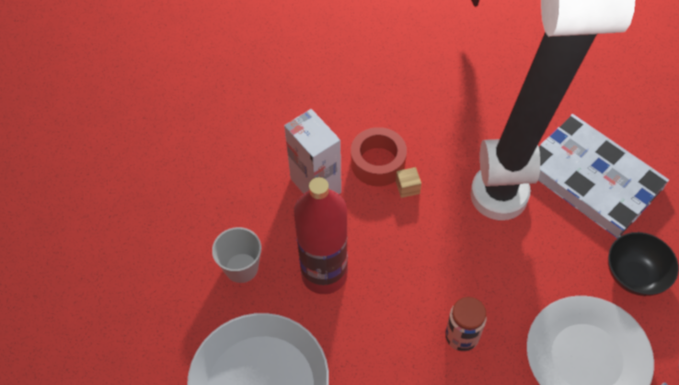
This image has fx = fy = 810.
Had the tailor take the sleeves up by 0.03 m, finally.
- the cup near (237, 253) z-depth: 1.55 m
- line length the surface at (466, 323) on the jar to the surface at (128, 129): 0.83 m
